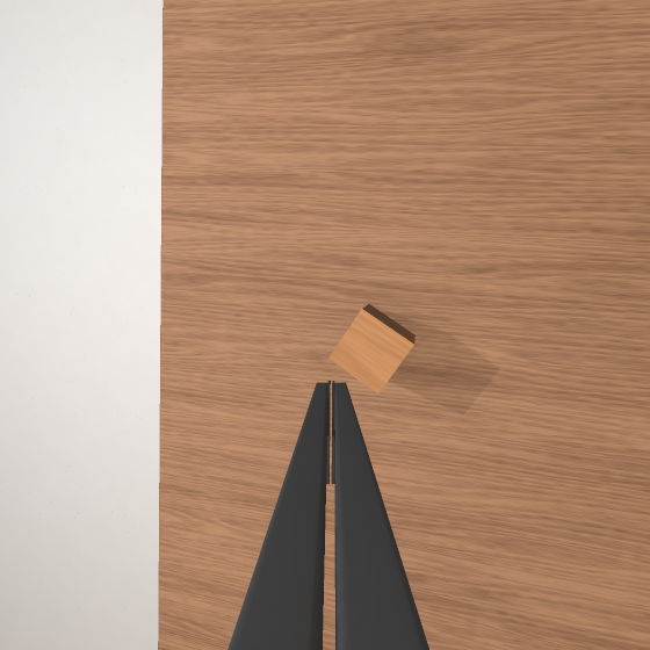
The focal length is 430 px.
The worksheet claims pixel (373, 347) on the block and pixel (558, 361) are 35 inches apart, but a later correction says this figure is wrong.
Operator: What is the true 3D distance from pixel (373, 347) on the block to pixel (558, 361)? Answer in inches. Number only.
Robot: 5
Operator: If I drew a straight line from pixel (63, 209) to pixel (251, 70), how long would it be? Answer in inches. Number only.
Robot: 40
